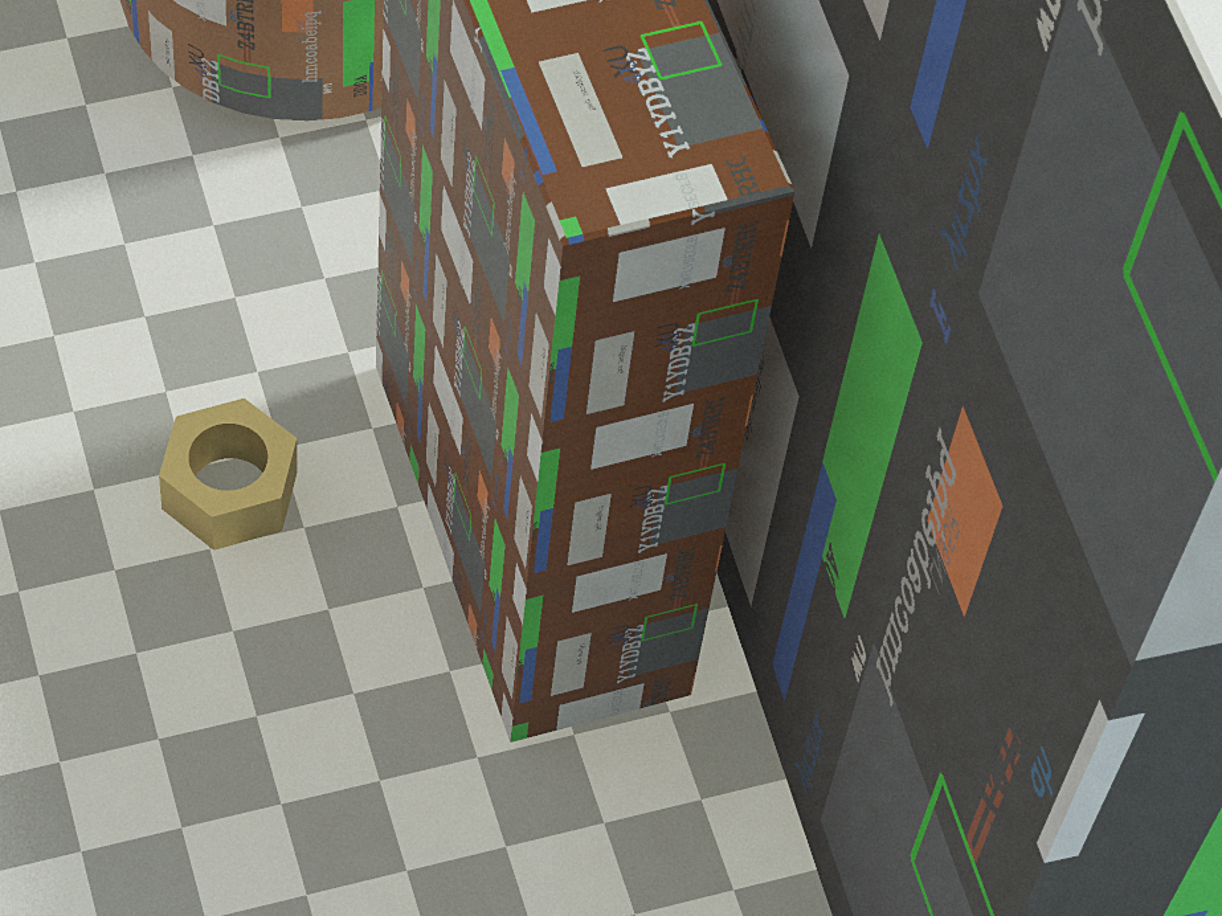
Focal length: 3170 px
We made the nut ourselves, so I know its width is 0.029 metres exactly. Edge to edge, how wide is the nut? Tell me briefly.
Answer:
0.029 metres wide.
